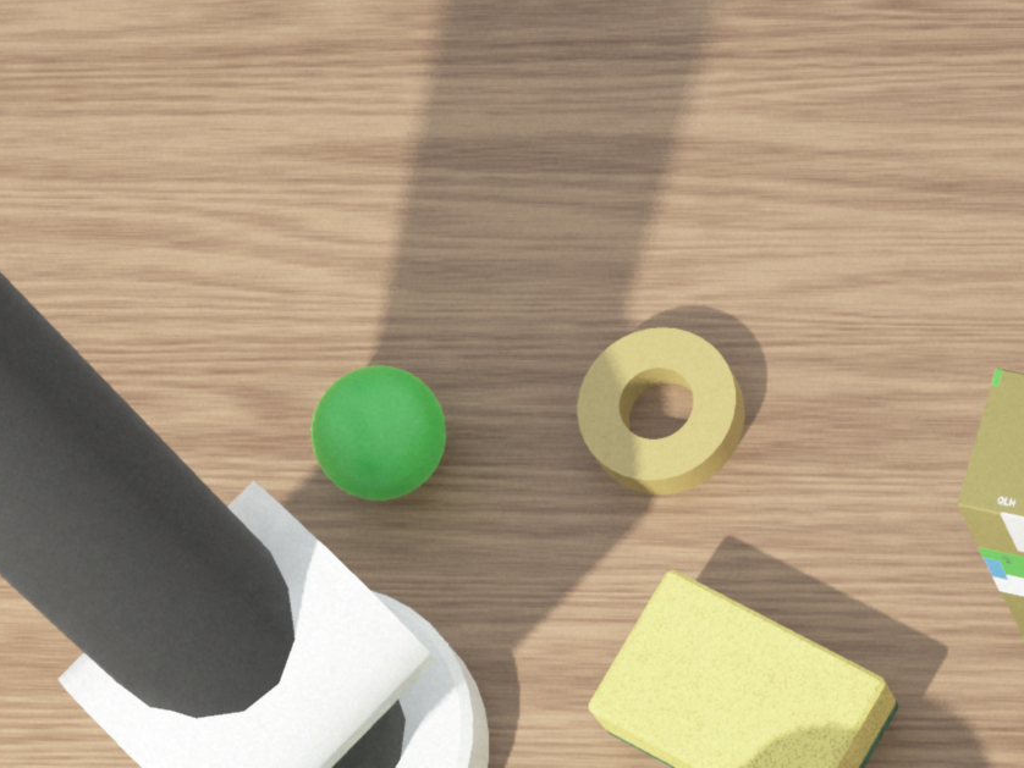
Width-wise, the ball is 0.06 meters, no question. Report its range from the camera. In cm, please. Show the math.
Physical span ≈ 6.0 cm (your figure)
Endpoints: (312, 432), (445, 432)
Span in the image = 445 - 312 = 133 px
Focal length ≈ 4820 px
Depth = focal length * physical span / span in the image = 4820 * 6.0 / 133 = 217.4 cm
